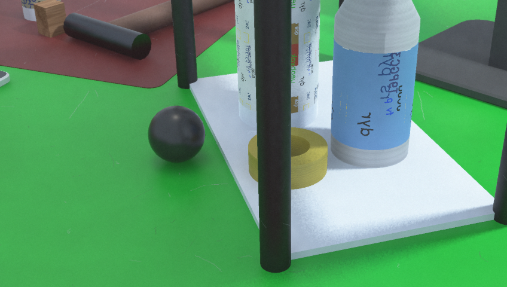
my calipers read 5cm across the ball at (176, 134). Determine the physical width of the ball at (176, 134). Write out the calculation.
Real size = 5.0 cm (as stated)
So the width is 5.0 cm.
